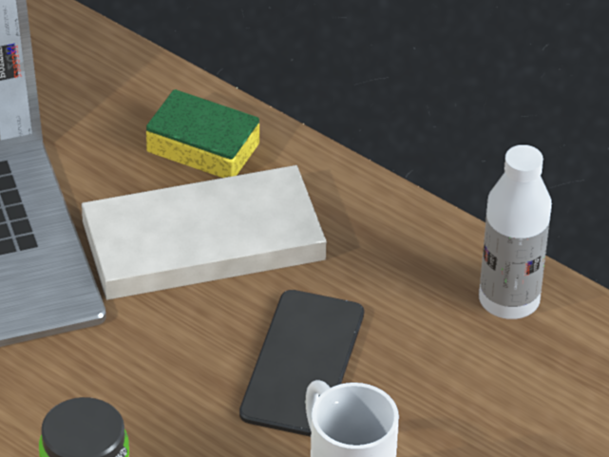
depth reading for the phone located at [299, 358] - 2.3 metres.
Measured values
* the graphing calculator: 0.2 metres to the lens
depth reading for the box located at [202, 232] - 2.4 metres.
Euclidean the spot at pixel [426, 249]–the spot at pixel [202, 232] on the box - 0.2 metres.
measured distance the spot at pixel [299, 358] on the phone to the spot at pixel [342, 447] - 0.2 metres.
